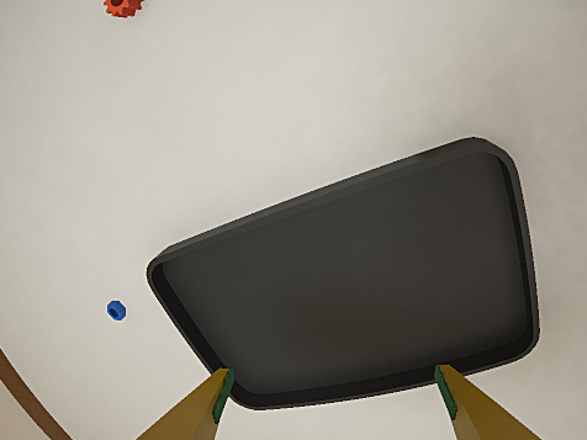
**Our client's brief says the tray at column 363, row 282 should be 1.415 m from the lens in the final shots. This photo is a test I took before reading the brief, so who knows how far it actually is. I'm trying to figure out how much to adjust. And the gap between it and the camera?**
0.215 m

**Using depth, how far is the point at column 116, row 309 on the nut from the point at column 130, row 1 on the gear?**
0.244 m

